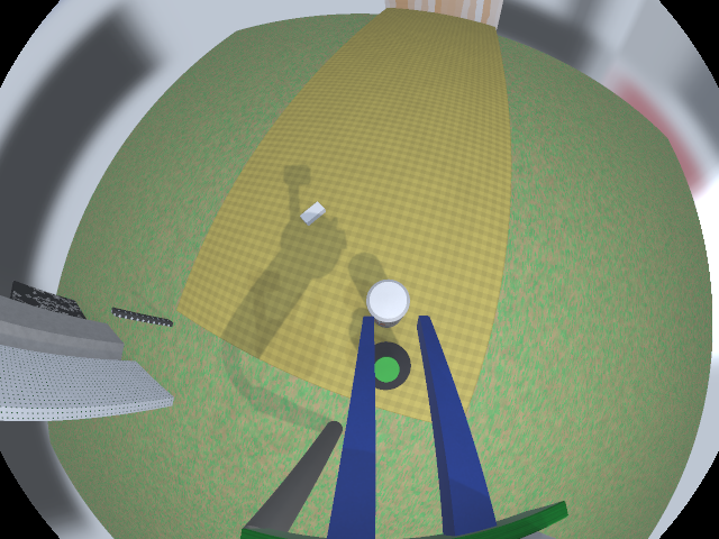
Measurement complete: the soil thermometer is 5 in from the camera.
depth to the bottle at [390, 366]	11 in.
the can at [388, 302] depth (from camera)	12 in.
